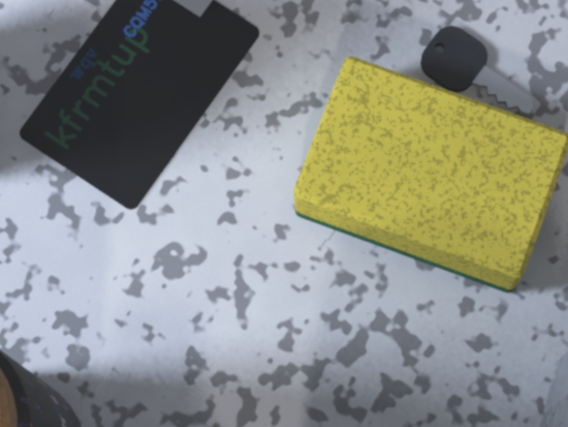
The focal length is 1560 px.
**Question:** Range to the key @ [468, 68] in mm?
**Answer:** ~592 millimeters

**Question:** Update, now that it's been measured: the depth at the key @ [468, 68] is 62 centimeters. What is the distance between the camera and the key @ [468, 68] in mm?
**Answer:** 620 millimeters

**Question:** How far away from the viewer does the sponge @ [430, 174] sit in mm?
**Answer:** ~580 millimeters

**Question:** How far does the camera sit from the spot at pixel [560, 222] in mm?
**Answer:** ~608 millimeters

